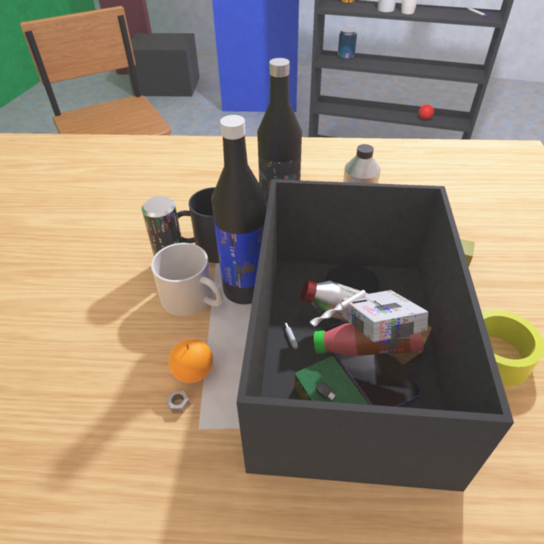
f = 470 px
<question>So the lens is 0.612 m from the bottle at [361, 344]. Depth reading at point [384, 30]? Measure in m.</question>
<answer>3.461 m</answer>
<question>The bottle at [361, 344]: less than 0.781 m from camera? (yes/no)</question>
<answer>yes</answer>
